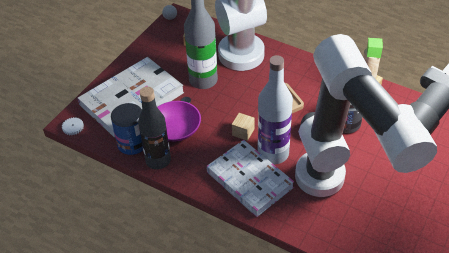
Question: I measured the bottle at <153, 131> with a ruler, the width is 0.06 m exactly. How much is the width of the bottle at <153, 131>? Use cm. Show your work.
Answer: Actual span: about 6.0 cm (as stated)
No estimate is needed, so the answer is 6.0 cm.
